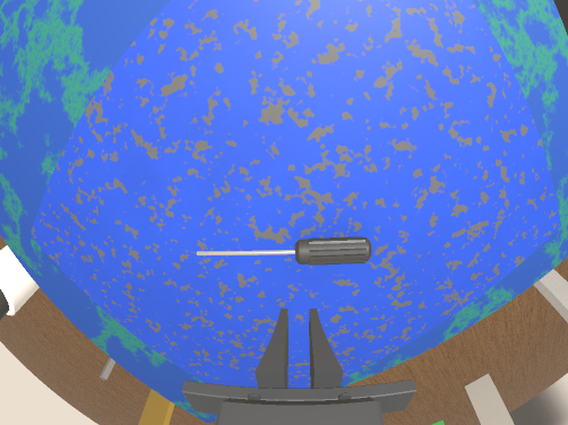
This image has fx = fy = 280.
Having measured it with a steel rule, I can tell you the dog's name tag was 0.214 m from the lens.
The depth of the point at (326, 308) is 0.238 m.
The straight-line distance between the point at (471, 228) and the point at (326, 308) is 0.145 m.
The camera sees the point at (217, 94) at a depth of 0.172 m.
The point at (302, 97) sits 0.171 m from the camera.
